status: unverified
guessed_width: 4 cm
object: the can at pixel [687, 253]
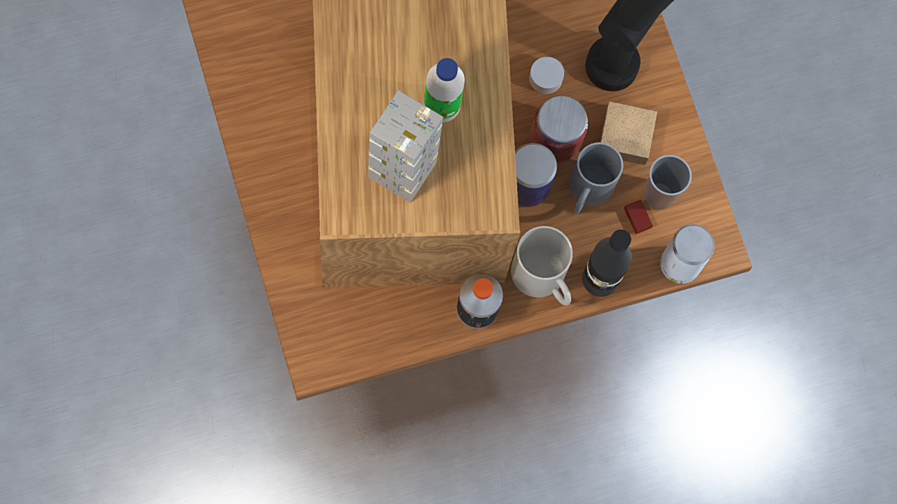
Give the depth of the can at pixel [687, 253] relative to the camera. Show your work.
True span ≈ 6.5 cm
Endpoints: (669, 242), (704, 265)
Span in the image = √((704 − 669)² + (265 − 242)²) = 42 px
Focal length ≈ 1850 px
Depth = focal length × true span ÷ span in the image = 1850 × 6.5 ÷ 42 = 286.3 cm
